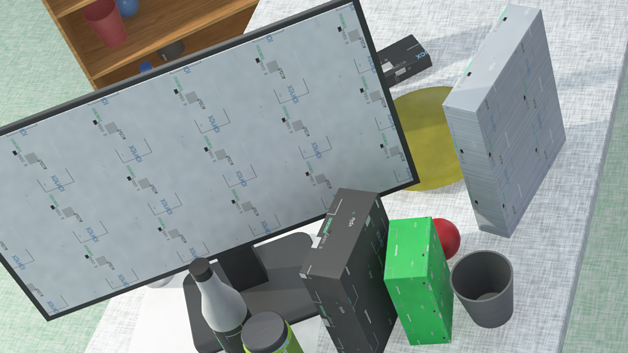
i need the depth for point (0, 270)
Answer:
~3.05 m
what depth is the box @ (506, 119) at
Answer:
~1.68 m
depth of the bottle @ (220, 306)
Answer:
~1.65 m
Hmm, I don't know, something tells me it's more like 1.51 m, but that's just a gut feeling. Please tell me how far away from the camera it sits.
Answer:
~1.65 m
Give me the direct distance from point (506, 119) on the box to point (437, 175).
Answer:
~0.25 m
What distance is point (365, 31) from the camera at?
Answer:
~1.54 m
